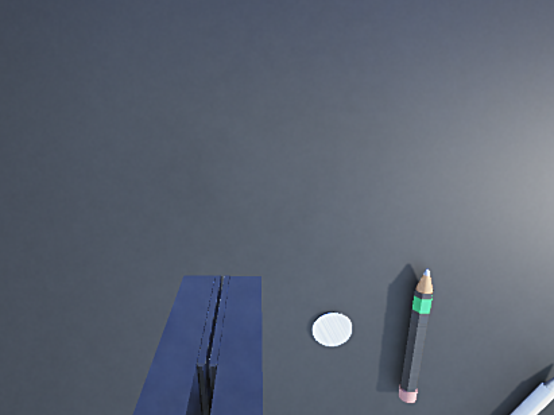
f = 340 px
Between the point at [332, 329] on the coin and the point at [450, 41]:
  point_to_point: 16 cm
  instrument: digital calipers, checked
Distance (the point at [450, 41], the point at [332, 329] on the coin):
16 cm
